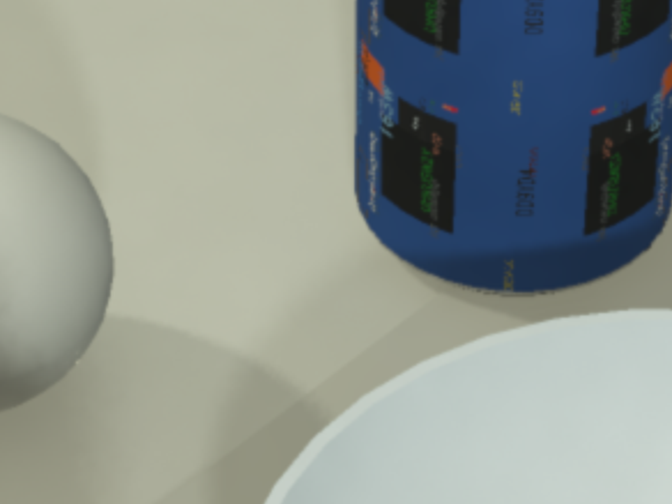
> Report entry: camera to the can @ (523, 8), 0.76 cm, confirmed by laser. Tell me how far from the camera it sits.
About 0.759 m, going by the photo. Is 0.76 cm a typo?
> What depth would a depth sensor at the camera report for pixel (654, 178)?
0.811 m
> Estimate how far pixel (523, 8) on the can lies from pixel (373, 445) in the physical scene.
0.099 m
